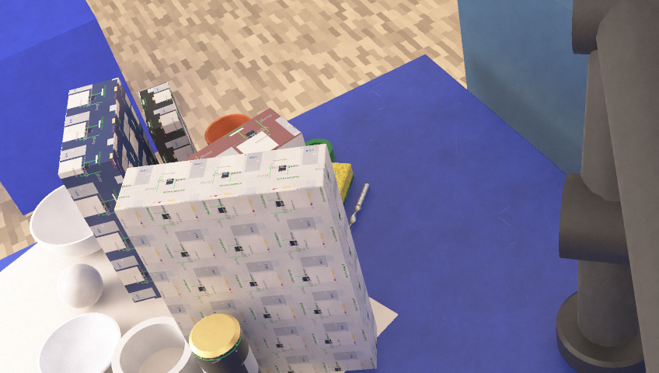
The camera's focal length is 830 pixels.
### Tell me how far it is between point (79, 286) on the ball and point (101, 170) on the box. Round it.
20 cm

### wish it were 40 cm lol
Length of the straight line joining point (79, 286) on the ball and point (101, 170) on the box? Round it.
20 cm

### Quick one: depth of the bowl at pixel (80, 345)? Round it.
102 cm

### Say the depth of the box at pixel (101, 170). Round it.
90 cm

